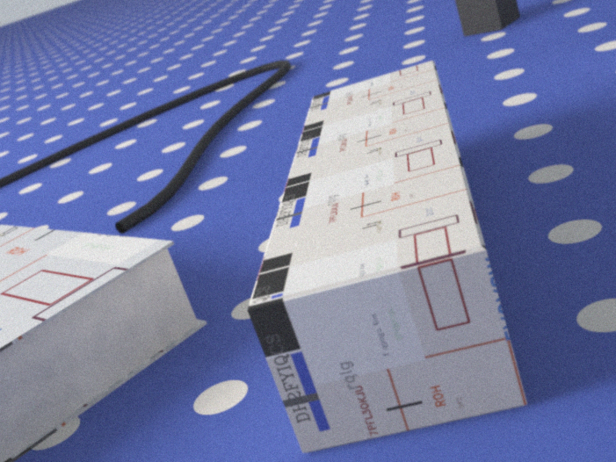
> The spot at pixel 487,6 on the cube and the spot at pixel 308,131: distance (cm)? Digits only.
28.1
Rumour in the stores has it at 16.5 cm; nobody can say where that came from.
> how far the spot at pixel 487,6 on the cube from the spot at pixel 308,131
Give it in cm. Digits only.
28.1
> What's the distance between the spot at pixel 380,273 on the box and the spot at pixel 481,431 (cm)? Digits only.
4
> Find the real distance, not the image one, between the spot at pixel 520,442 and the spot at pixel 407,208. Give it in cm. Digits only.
5.8
